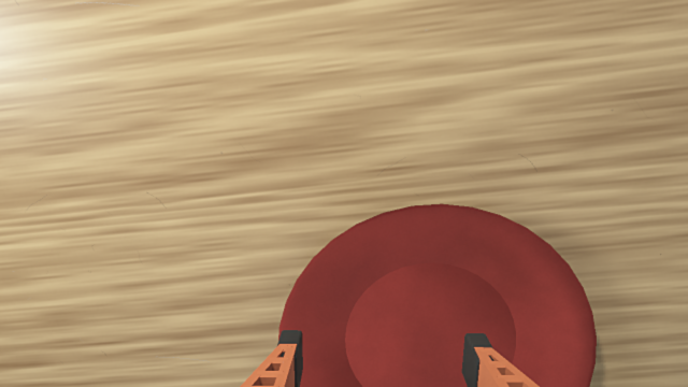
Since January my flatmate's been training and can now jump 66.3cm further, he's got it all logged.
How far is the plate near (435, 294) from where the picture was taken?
The plate near (435, 294) sits 27.3cm from the camera.

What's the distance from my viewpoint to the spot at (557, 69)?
The z-distance from the camera to the spot at (557, 69) is 24.4cm.

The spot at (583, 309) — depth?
The camera sees the spot at (583, 309) at a depth of 25.3cm.

